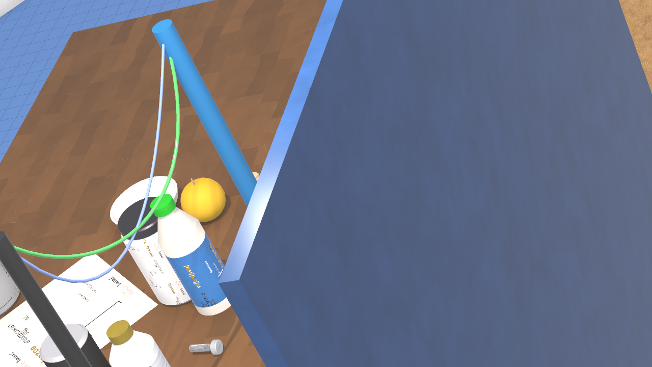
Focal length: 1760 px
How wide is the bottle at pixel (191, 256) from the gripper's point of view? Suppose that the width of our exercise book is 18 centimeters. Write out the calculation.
Distance ≈ 225.8 cm
Opposite edges: (171, 265), (211, 242)
Apparent span = sqrt((211 - 171)^2 + (265 - 242)^2) = 46 px
Real span = distance * apparent span / focal length = 225.8 * 46 / 1760 = 5.9 cm
